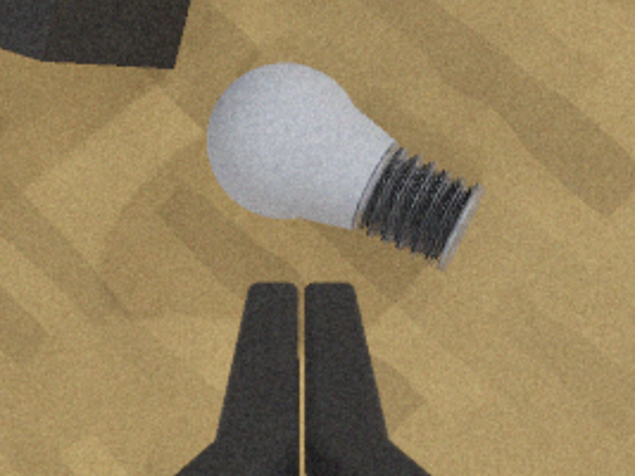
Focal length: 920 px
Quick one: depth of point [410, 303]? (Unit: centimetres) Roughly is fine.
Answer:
27 cm
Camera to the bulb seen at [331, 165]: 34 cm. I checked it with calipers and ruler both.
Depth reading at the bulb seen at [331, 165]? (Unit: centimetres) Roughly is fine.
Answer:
34 cm
